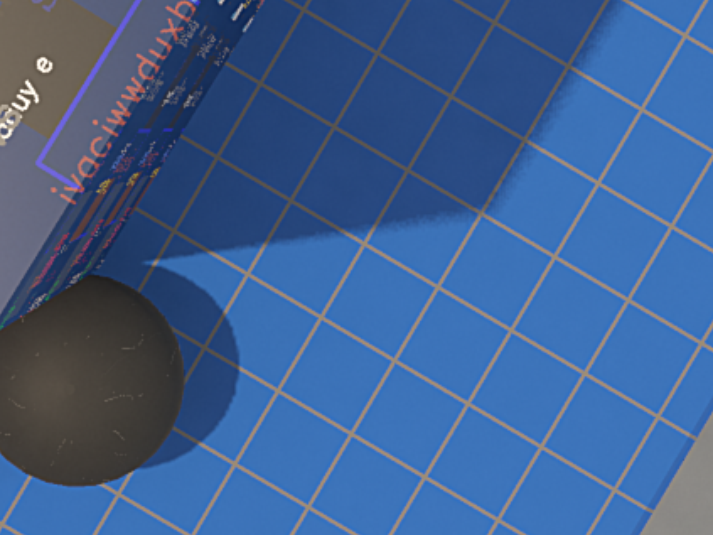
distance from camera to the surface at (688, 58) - 61.6 cm
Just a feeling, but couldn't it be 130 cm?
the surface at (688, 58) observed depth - 61.6 cm
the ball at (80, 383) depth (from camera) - 57.5 cm
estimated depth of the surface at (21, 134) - 42.2 cm
